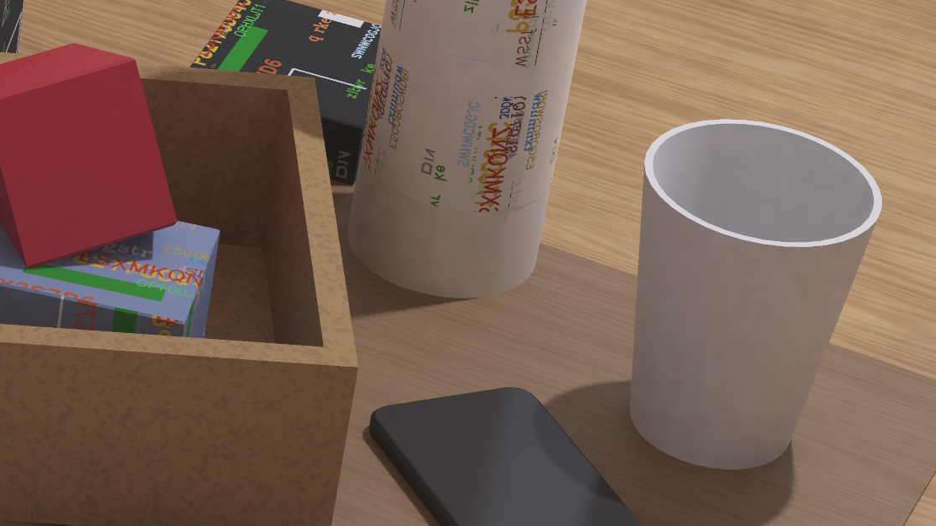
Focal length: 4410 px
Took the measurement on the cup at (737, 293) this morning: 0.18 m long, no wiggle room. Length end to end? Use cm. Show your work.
Actual size ≈ 18.0 cm (your figure)
No estimate is needed, so the answer is 18.0 cm.
